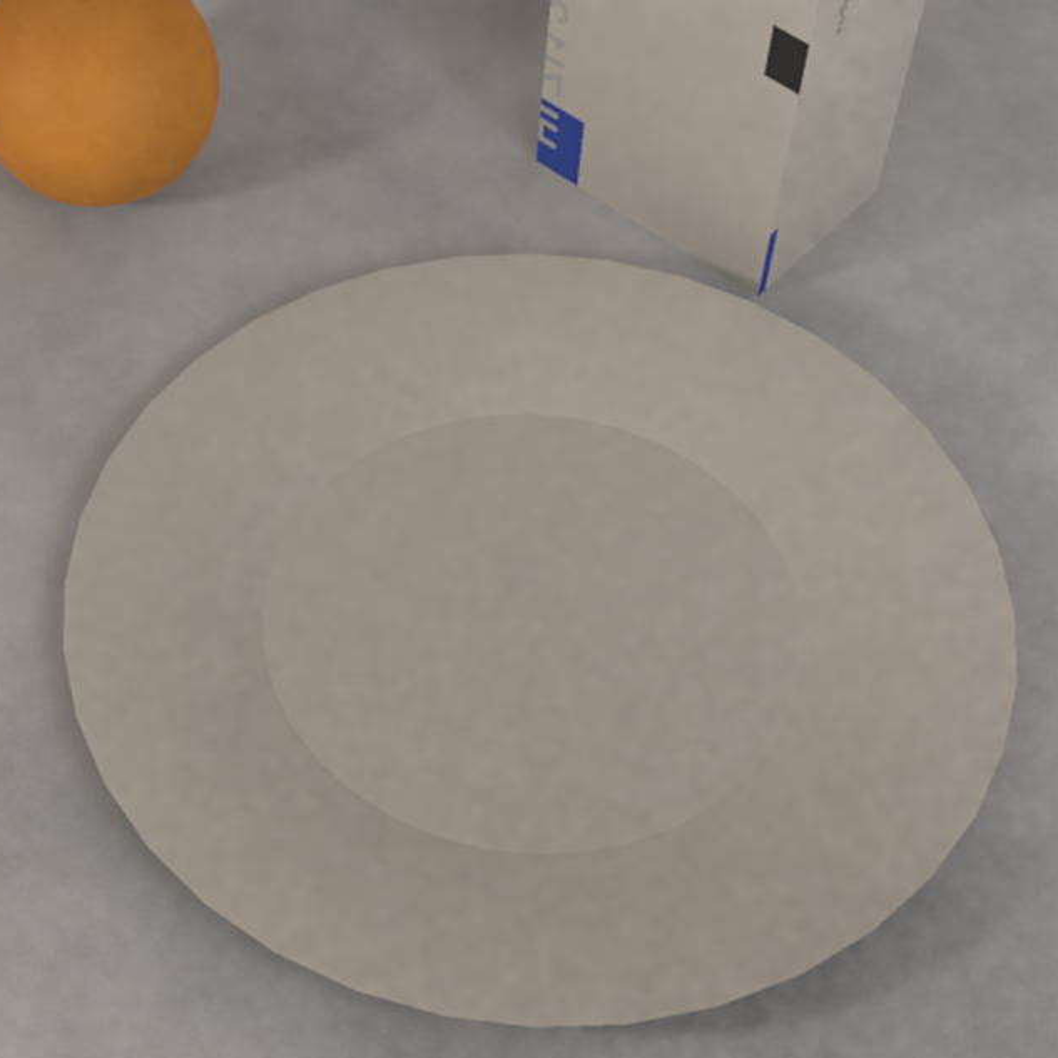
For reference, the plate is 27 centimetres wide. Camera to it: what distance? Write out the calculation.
Actual size ≈ 27.0 cm, as given
Edges: (64, 640), (1015, 640)
Apparent size = 1015 - 64 = 951 px
Focal length ≈ 2430 px
Depth = focal length * actual size / apparent size = 2430 * 27.0 / 951 = 69.0 cm
